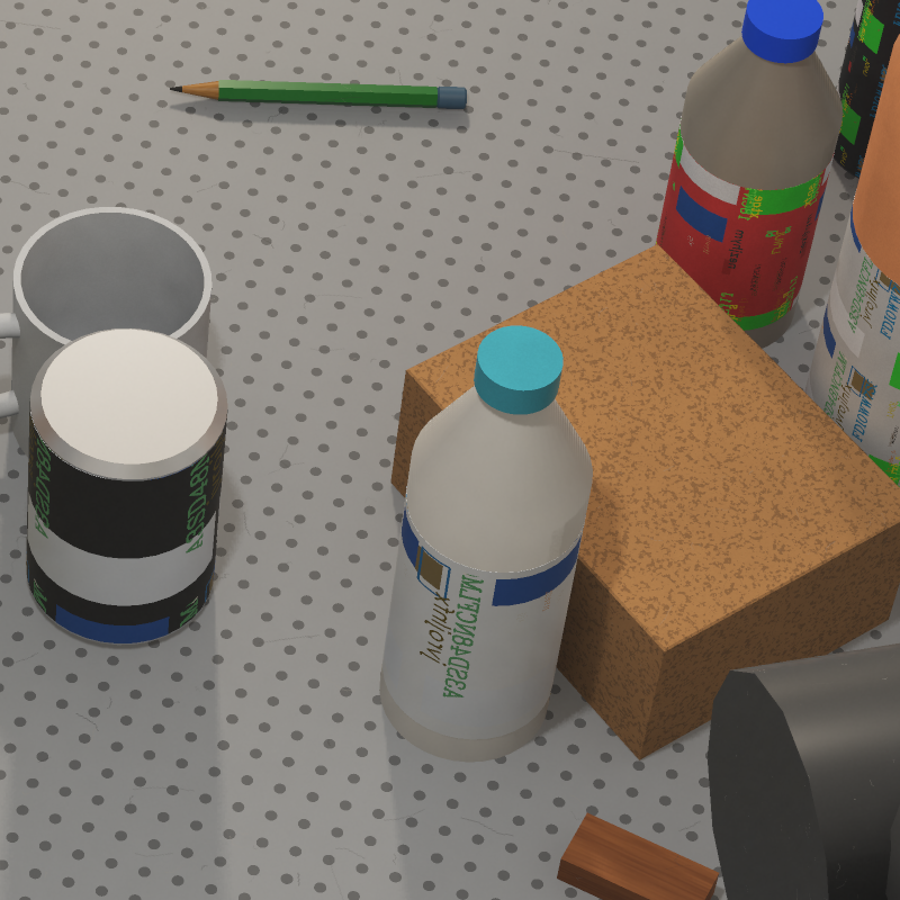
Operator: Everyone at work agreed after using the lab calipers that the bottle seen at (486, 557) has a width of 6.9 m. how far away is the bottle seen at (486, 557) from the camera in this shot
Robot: 1.41 m
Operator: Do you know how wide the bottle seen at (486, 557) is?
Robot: That 6.9 m doesn't fit this picture. I'd estimate 0.06 m.
